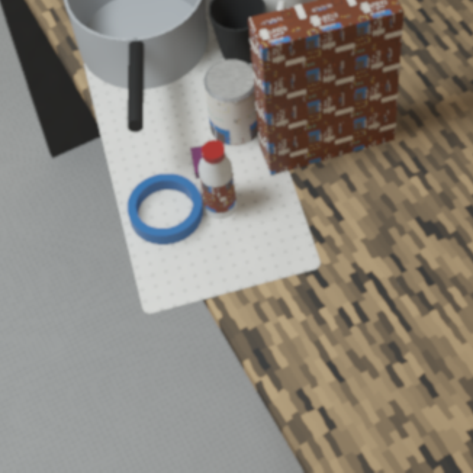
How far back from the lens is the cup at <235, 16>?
1.78 m.

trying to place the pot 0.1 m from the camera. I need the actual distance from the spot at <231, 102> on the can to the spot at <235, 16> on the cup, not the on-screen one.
0.22 m.

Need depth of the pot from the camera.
1.84 m.

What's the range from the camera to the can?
1.6 m.

